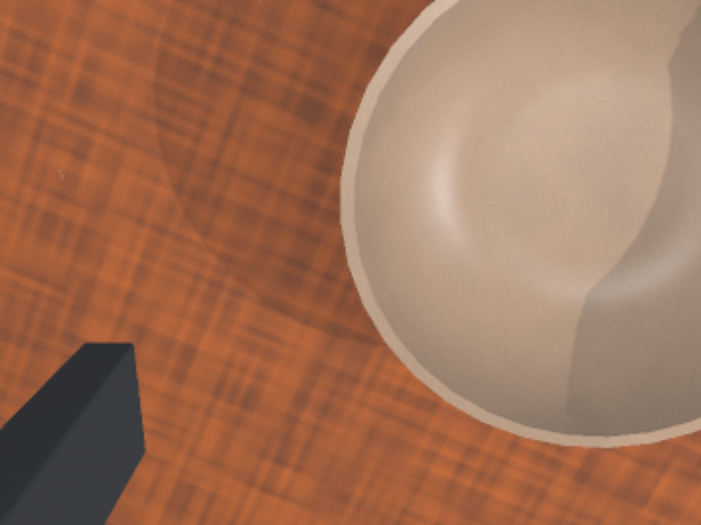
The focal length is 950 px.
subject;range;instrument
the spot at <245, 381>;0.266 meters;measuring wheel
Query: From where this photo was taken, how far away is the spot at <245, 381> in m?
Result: 0.266 meters
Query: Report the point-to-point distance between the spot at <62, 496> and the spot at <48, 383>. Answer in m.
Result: 0.016 meters
